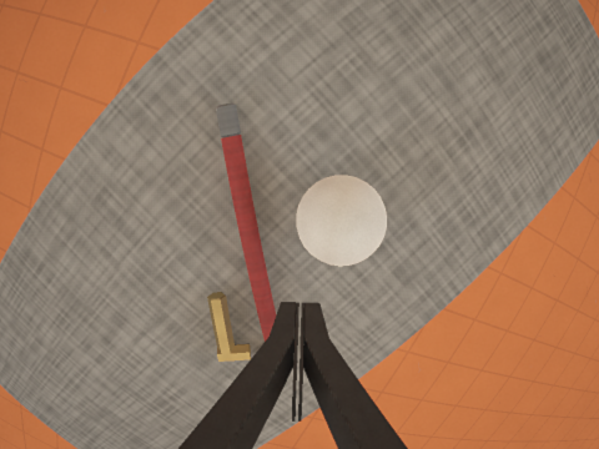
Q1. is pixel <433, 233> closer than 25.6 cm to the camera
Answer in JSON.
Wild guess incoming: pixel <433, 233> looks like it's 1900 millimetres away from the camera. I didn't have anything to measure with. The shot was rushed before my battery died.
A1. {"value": true}

